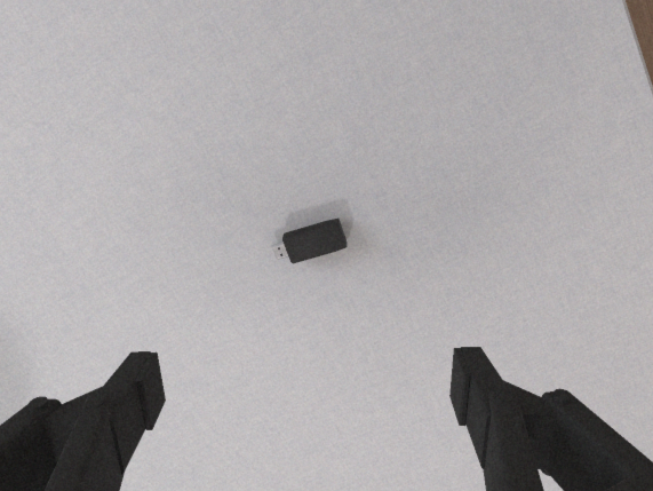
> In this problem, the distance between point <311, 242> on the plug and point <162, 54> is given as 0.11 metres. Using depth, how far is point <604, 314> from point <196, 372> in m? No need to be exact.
Around 0.23 metres
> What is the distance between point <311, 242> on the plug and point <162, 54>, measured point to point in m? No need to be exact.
0.11 metres
